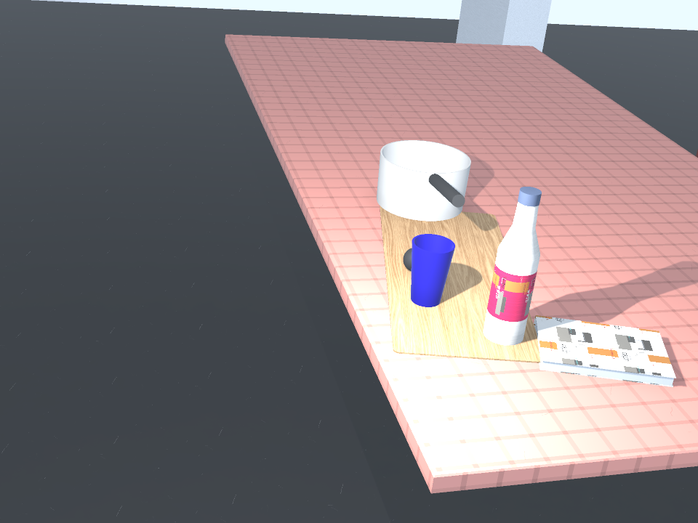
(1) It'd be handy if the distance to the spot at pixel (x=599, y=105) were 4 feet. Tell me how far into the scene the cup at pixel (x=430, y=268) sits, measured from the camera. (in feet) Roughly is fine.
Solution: Roughly 5 feet from the viewpoint.
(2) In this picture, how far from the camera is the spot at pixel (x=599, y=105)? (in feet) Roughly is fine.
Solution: 8 feet.
